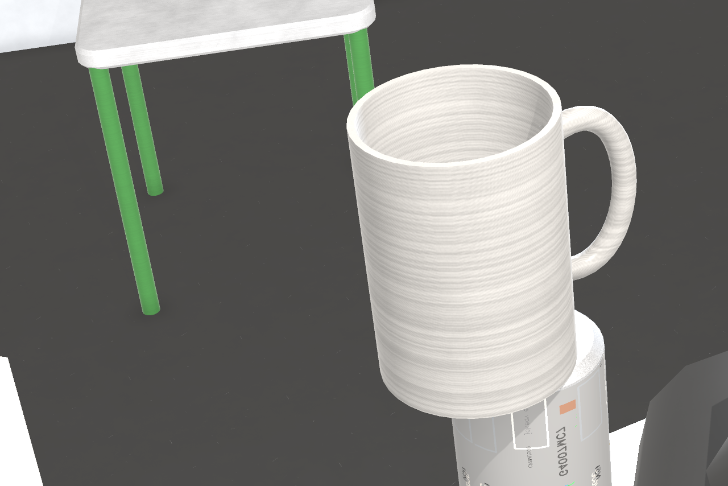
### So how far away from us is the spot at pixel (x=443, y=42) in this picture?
343.1 centimeters

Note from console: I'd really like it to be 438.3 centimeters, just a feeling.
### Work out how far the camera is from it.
343.1 centimeters

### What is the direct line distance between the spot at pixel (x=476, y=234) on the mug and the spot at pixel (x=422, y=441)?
176.5 centimeters

